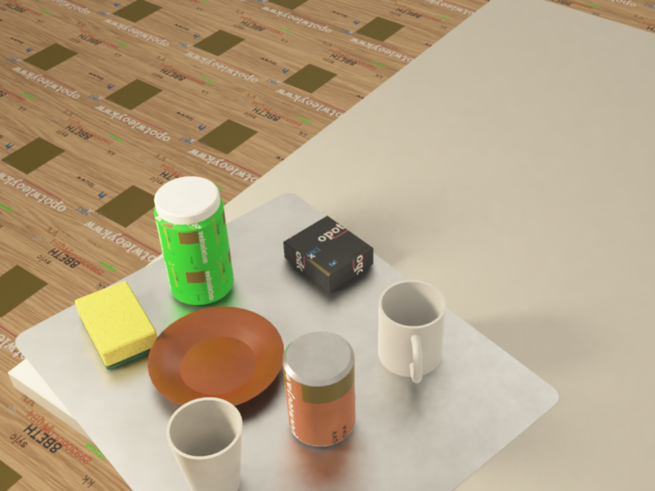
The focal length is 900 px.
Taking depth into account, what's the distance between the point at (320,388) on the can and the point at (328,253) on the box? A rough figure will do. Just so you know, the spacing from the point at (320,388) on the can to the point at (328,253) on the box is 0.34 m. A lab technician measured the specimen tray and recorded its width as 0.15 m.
Straight line: 0.34 m.
